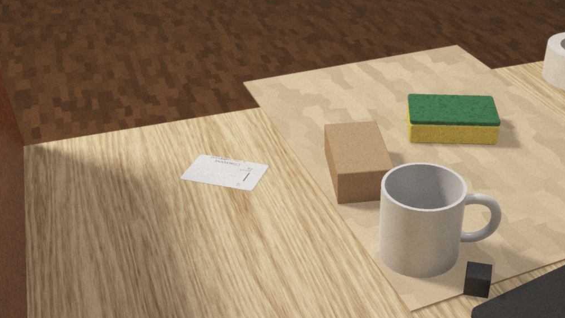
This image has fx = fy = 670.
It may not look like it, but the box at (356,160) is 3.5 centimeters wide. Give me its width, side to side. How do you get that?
Actual size ~ 3.5 cm (your figure)
Answer: 3.5 cm
